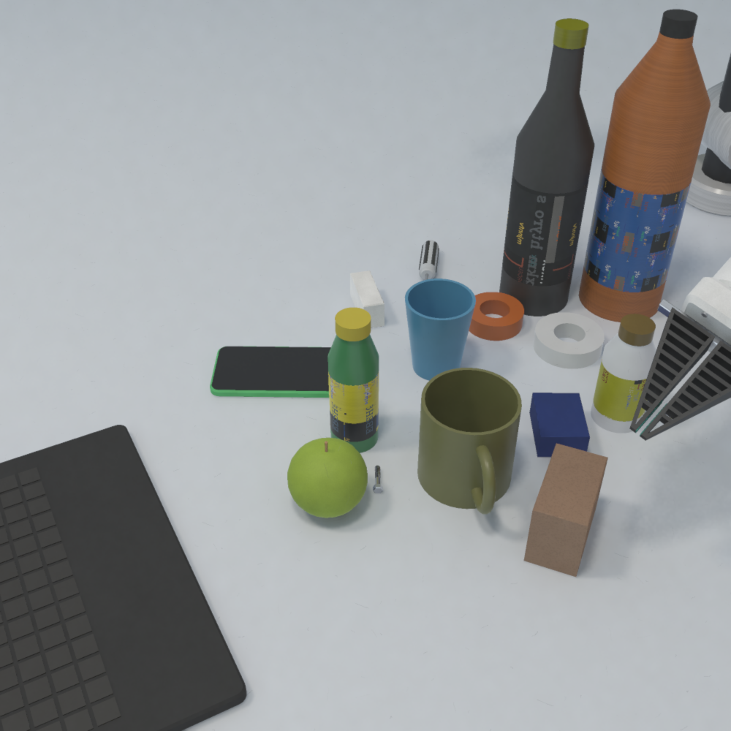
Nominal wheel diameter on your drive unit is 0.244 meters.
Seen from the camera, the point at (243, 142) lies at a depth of 1.308 meters.
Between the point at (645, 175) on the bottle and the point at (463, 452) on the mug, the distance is 0.34 meters.
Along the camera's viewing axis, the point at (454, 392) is 0.804 meters out.
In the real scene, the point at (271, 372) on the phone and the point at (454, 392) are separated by 0.202 meters, point to point.
